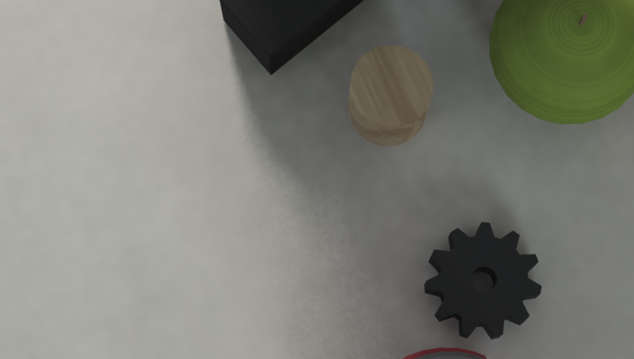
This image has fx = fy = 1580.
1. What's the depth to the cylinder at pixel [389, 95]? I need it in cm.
75 cm.
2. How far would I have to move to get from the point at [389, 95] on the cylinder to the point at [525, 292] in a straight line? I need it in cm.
11.5 cm.
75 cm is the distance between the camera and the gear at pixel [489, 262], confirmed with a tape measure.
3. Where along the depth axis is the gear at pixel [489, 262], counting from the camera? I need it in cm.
75 cm.
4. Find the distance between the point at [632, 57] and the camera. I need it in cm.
72.5 cm.
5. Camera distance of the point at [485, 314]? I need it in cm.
74.5 cm.
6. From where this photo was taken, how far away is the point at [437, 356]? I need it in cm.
64.7 cm.
